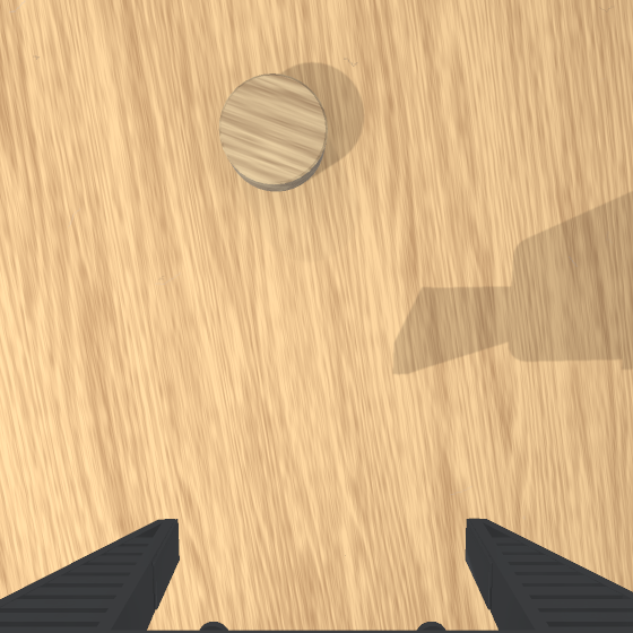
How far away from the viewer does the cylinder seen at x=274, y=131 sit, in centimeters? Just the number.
21.7
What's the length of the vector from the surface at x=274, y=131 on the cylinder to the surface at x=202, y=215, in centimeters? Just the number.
4.7
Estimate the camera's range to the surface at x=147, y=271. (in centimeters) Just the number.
24.2
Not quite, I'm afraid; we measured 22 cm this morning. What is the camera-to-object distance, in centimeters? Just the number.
22
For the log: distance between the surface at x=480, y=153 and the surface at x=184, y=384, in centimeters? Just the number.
14.2
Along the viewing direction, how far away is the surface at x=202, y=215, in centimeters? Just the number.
21.9
